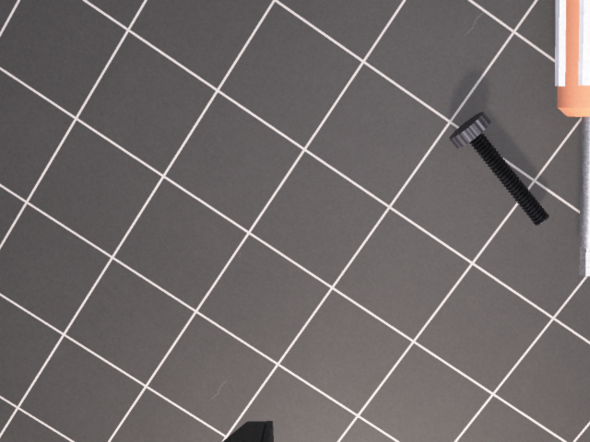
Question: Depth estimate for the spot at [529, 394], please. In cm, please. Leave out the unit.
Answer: 25.5

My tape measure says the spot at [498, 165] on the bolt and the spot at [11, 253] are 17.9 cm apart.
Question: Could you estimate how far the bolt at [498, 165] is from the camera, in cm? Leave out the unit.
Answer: 23.1

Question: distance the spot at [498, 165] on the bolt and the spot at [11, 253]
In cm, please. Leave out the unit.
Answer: 17.9

